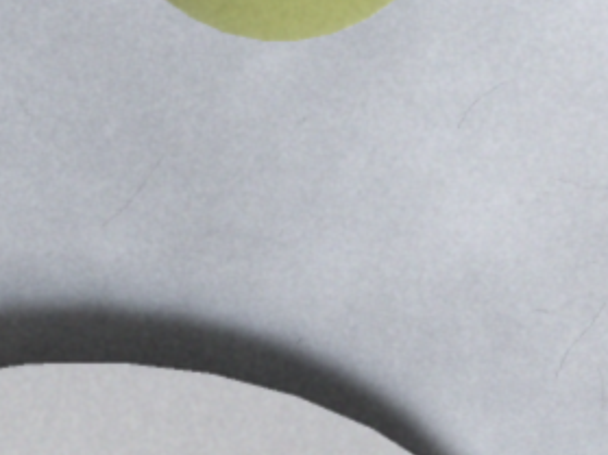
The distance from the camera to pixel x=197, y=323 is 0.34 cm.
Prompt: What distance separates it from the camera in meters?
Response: 0.34 cm can't be right. It looks like about 0.337 m.

